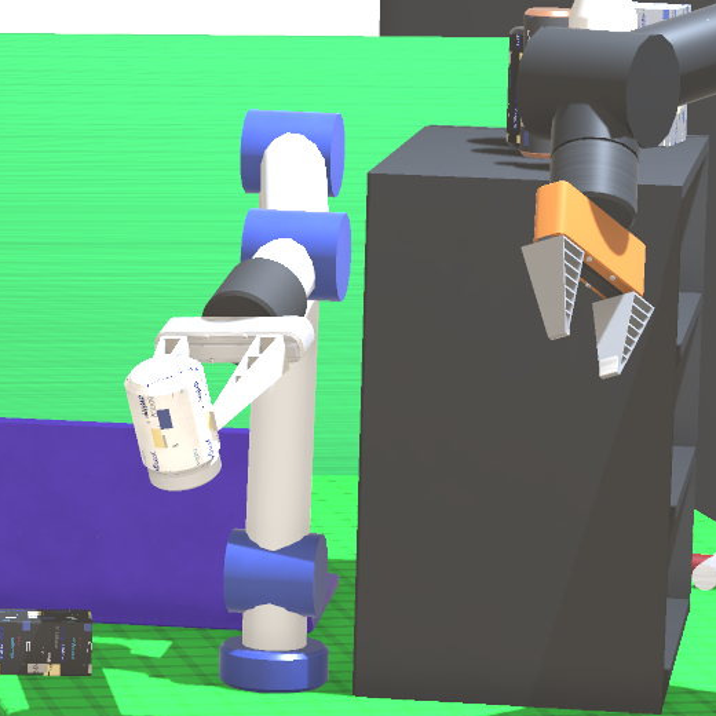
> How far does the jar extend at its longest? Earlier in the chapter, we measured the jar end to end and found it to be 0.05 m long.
0.05 m
